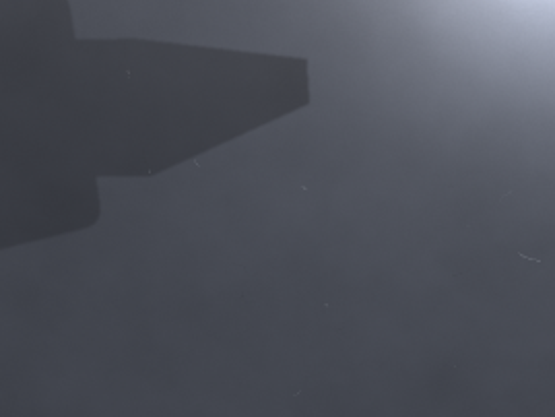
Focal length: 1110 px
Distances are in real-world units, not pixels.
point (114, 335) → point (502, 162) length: 167 millimeters
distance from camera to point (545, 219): 409 millimeters
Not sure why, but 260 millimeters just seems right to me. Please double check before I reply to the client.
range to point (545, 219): 409 millimeters
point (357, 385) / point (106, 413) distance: 104 millimeters
